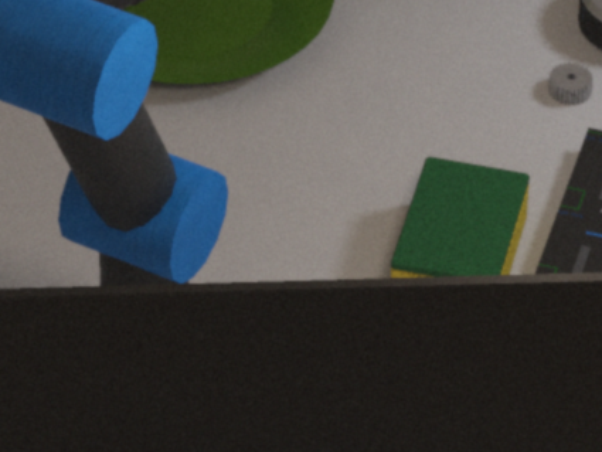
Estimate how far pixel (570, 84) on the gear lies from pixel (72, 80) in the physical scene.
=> 2 ft
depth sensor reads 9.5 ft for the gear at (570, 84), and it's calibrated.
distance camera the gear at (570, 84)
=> 9.5 ft
